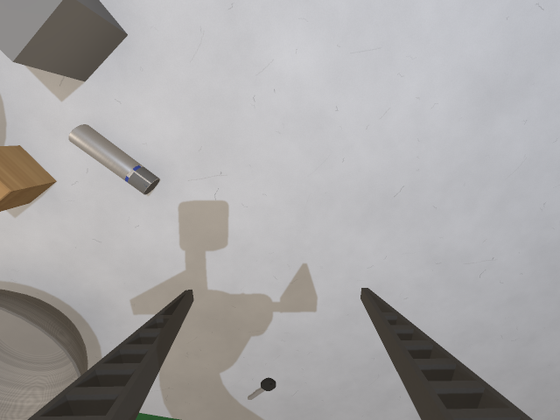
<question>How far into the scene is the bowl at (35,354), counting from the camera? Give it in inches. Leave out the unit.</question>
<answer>10</answer>
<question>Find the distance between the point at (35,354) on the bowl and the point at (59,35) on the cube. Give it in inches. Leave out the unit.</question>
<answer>13.2</answer>
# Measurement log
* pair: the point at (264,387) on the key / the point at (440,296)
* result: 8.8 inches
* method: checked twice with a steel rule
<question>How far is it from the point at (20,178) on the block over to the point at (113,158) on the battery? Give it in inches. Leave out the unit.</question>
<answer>2.6</answer>
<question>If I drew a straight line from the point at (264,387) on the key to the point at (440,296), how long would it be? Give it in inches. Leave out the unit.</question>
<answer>8.8</answer>
